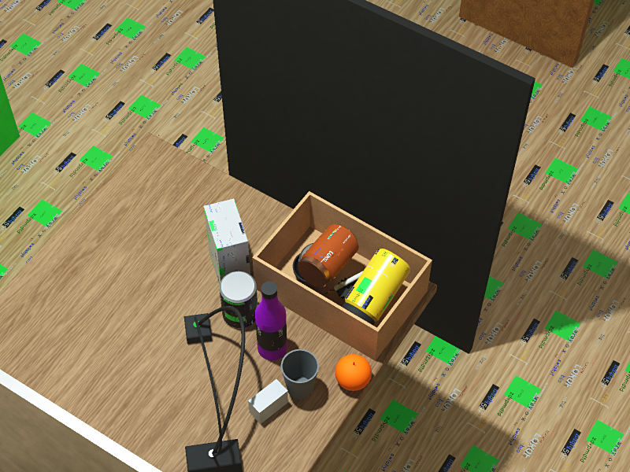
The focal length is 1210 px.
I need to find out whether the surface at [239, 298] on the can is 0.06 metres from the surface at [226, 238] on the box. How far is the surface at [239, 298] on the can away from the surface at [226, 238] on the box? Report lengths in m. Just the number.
0.12
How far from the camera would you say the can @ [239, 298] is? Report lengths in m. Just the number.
2.38
